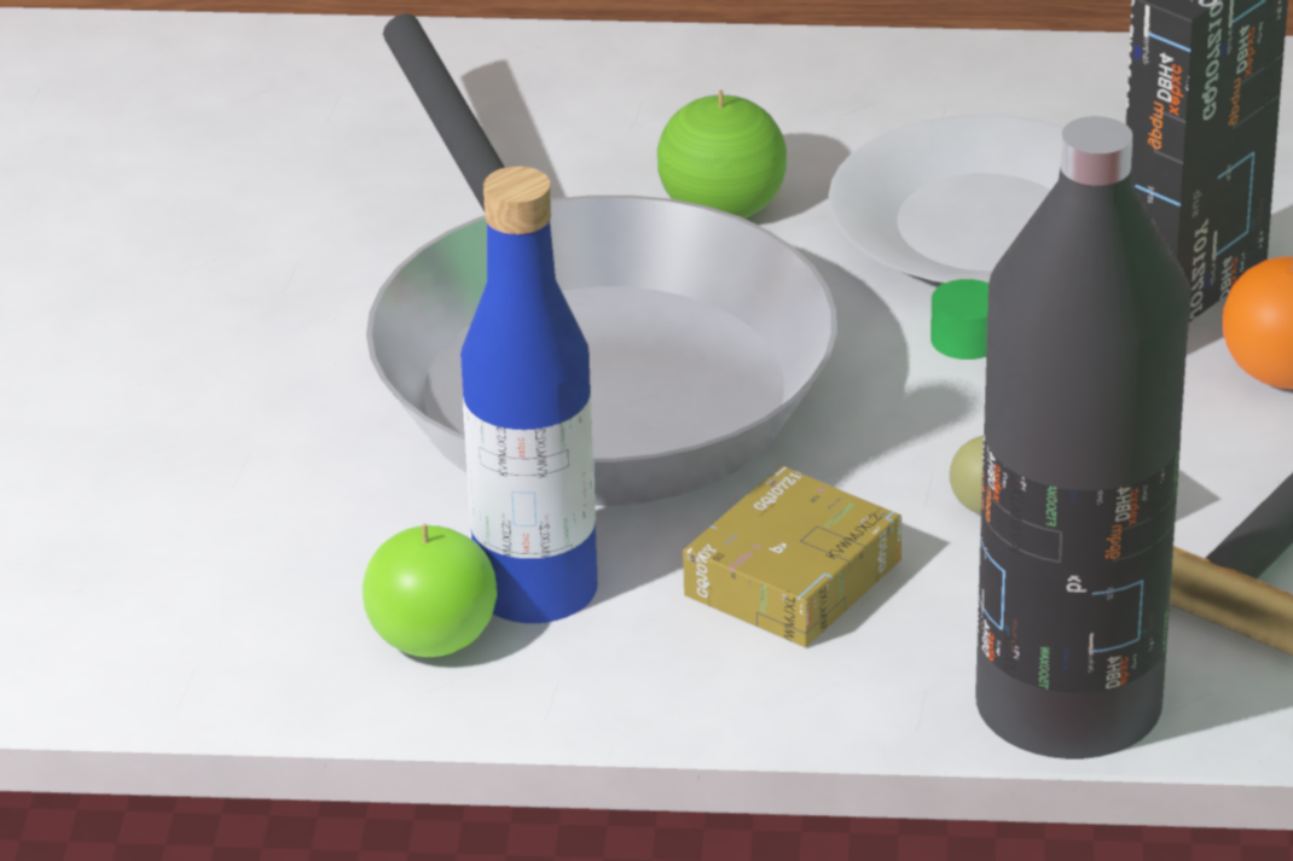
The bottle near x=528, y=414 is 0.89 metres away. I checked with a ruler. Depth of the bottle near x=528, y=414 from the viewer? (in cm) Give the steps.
Distance from the camera = 89.0 cm (as stated)
Answer: 89.0 cm
